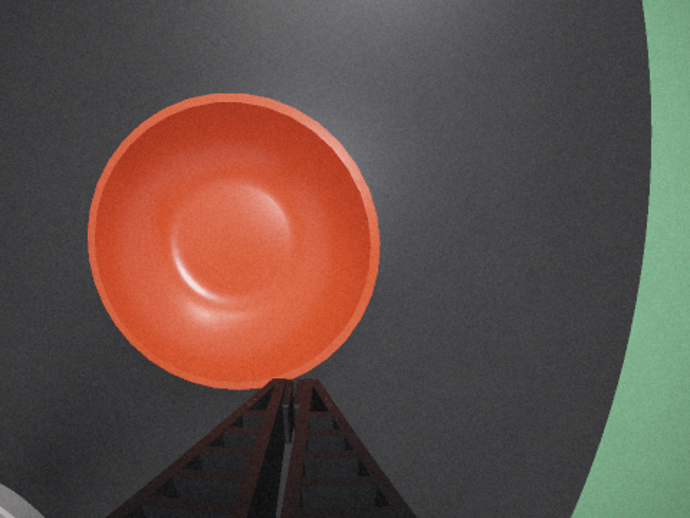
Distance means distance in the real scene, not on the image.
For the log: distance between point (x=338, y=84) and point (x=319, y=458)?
About 131 millimeters, straight-line.
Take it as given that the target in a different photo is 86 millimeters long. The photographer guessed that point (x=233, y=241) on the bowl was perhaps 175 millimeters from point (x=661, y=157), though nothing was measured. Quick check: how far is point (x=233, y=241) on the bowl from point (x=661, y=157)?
~1213 millimeters
